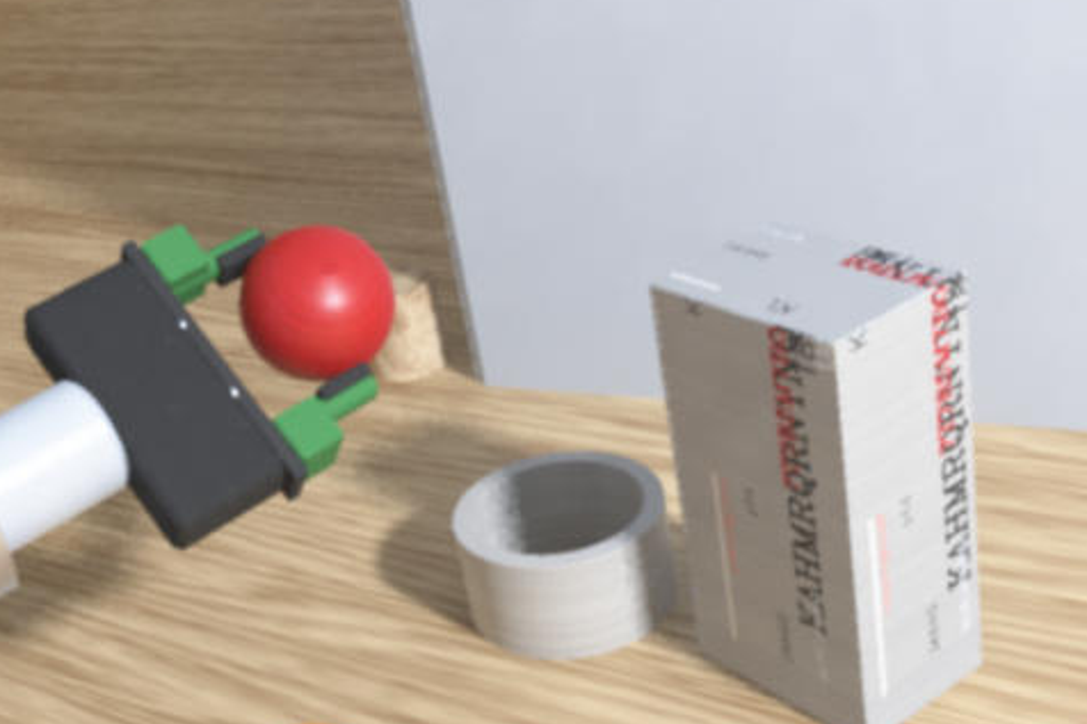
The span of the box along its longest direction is 18.8 centimetres.
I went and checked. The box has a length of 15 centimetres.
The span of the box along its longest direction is 15 centimetres.
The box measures 8.6 centimetres across.
